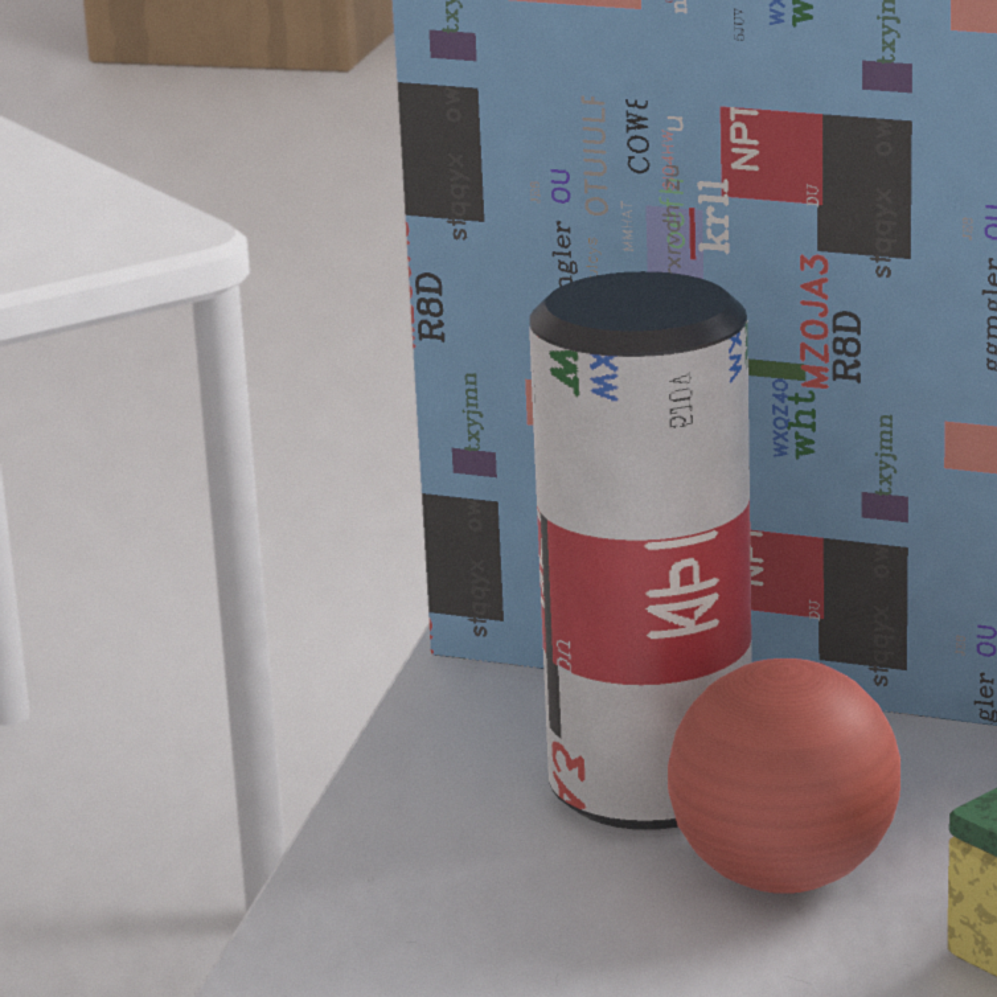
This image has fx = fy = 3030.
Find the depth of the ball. 708mm
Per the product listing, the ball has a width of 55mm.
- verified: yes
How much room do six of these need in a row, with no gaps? 330mm
